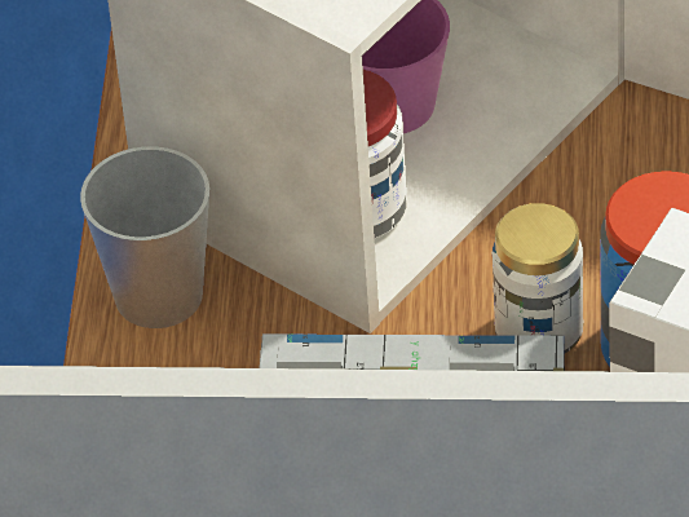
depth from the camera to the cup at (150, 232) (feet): 8.8
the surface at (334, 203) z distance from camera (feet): 8.5
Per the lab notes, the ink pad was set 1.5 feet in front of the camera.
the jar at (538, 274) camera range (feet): 8.4
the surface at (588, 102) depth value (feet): 9.1
